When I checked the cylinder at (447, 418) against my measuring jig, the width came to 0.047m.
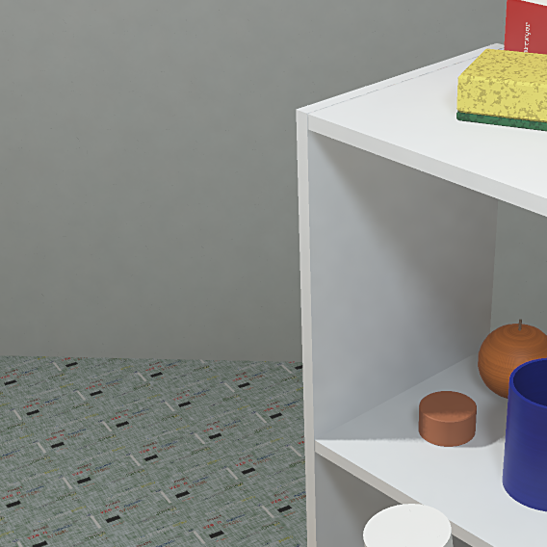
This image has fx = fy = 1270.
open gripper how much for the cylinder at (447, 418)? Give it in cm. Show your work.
Real size ≈ 4.7 cm (from the question)
There's nothing to calculate: the width is 4.7 cm.
